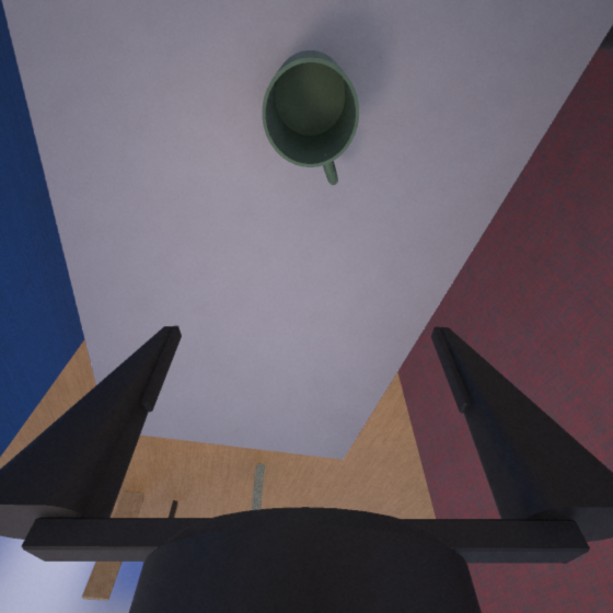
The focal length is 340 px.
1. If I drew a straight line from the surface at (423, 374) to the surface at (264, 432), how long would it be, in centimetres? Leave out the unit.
52
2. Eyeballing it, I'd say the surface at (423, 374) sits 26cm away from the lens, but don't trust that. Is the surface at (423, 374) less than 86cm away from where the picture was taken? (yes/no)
No.
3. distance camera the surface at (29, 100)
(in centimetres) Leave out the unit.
39
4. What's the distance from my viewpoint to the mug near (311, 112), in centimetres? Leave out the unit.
39
